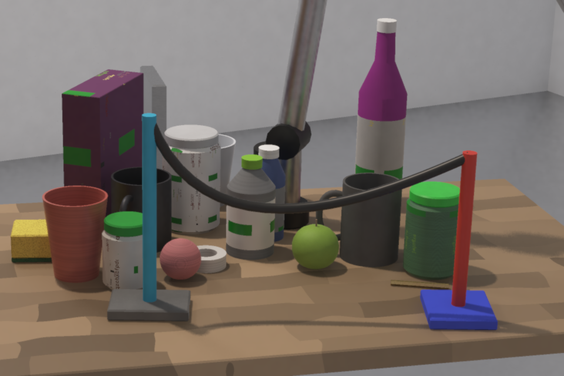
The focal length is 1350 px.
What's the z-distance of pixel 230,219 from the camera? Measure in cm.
192 centimetres
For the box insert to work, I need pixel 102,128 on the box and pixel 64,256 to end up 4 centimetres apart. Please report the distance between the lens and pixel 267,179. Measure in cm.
192 centimetres
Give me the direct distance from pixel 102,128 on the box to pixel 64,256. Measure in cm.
23 centimetres
